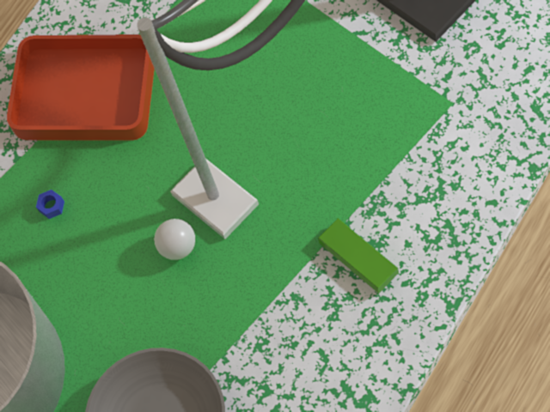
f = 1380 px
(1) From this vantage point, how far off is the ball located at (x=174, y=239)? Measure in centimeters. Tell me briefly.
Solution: 142 cm, roughly.
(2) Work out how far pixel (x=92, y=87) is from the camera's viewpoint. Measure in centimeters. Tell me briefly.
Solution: It's 156 cm away.
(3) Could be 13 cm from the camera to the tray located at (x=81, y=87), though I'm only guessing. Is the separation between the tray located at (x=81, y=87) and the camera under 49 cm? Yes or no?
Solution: No.
